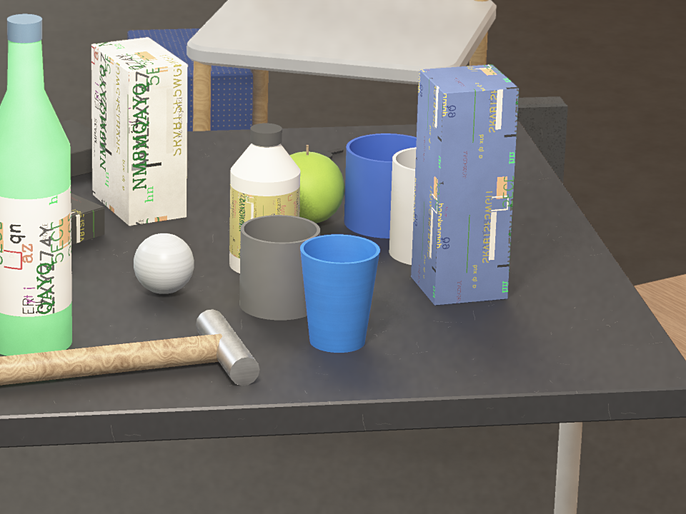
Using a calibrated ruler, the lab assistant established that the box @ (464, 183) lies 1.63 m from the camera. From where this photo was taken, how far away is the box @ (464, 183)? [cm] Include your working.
Distance from the camera = 163.0 cm (from the question)
Answer: 163.0 cm
